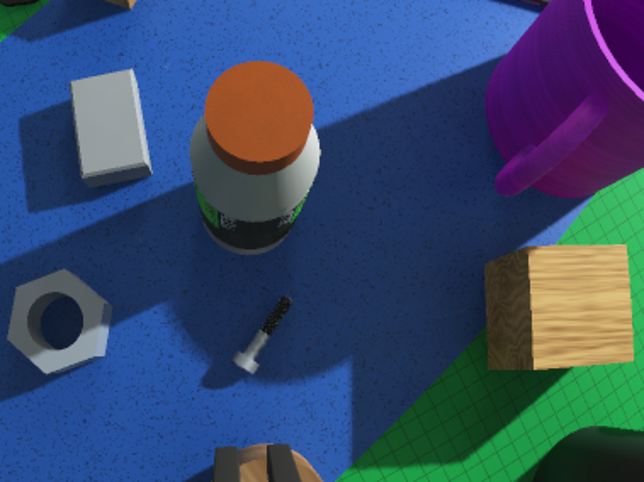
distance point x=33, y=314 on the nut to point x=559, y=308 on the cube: 8.5 in
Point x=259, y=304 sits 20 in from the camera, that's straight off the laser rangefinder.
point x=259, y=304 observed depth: 20 in
